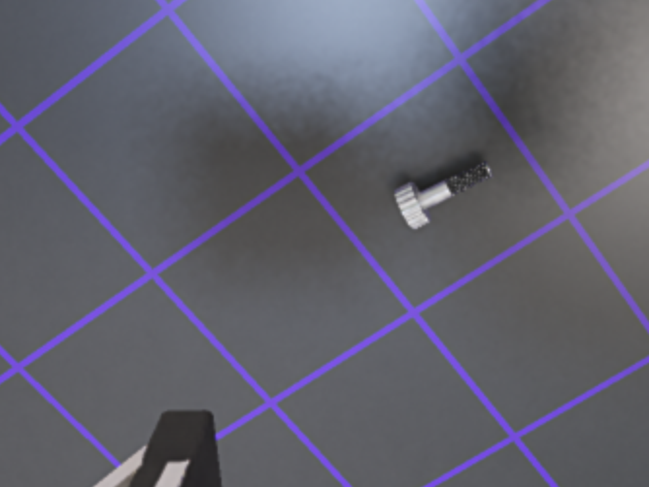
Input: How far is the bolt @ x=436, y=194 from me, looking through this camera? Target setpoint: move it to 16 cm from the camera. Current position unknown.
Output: The bolt @ x=436, y=194 sits about 18.3 cm away.
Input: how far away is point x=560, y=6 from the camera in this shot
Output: It's roughly 17 cm from the lens.
